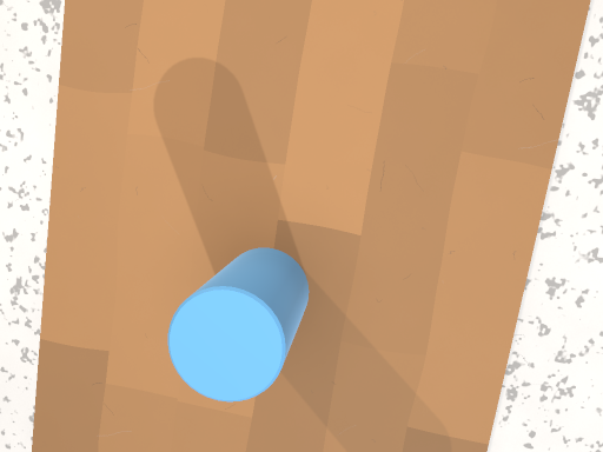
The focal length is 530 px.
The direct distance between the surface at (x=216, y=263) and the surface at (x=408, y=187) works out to 10 cm.
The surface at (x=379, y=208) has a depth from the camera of 24 cm.
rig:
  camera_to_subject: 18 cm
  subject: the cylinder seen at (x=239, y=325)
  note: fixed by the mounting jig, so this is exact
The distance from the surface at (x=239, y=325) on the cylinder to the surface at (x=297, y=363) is 9 cm.
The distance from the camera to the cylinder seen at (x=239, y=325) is 18 cm.
